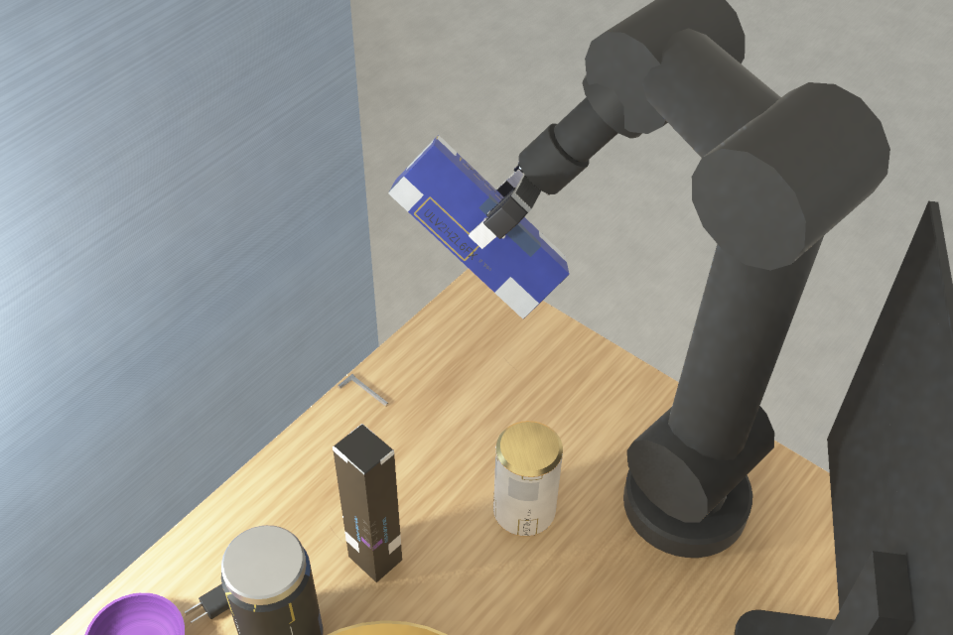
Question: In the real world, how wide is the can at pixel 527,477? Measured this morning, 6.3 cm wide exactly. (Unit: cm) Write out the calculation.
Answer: Physical size ≈ 6.3 cm (from the question)
Answer: 6.3 cm
